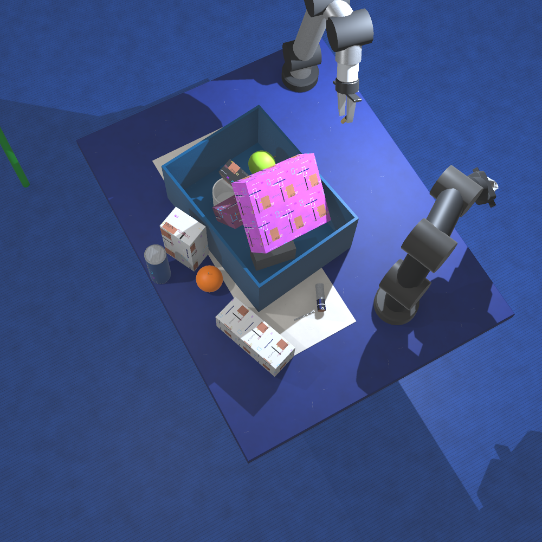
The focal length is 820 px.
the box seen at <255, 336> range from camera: 2 metres.
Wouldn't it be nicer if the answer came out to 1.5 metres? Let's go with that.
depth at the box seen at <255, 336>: 2 metres.
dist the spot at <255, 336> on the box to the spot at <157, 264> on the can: 0.3 metres.
